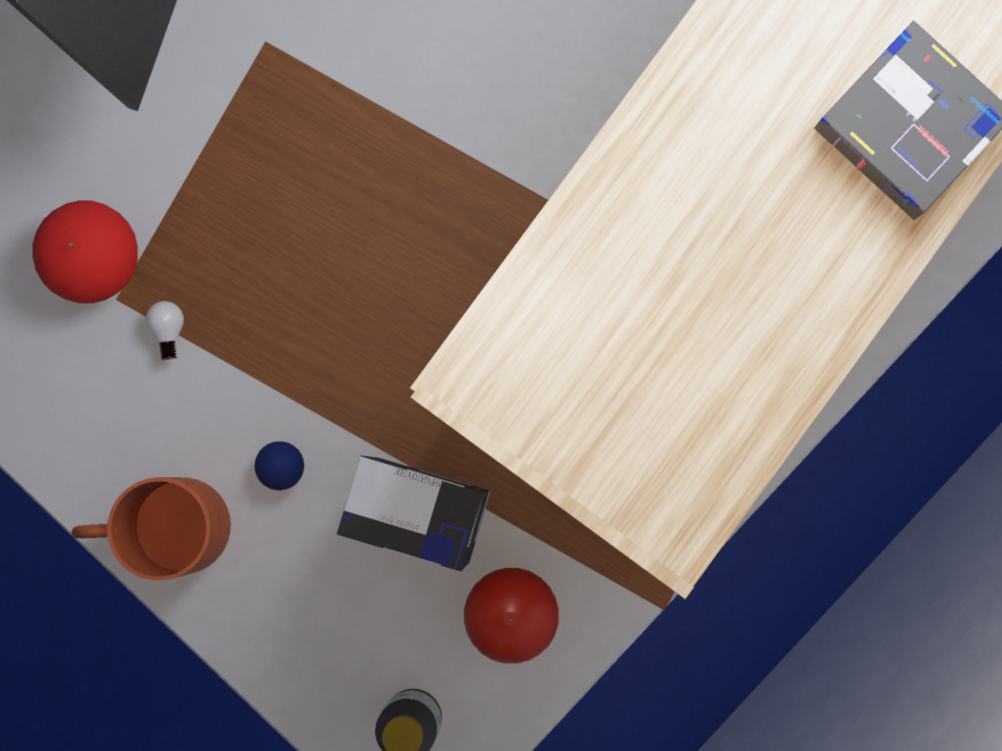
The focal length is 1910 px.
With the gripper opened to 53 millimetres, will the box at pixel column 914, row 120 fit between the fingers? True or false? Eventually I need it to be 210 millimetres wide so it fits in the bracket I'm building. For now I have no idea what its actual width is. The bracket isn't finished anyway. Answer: false
